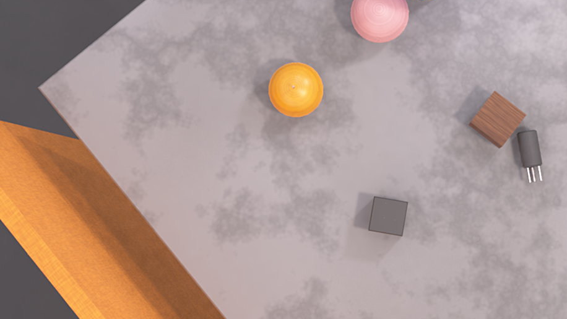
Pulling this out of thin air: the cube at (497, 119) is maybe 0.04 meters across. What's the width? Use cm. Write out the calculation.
Distance ≈ 147.4 cm
Opposite edges: (481, 107), (512, 131)
Span in pixels = sqrt((512 - 481)^2 + (131 - 107)^2) = 39 px
Focal length ≈ 1310 px
Physical span = distance * span in pixels / focal length = 147.4 * 39 / 1310 = 4.4 cm
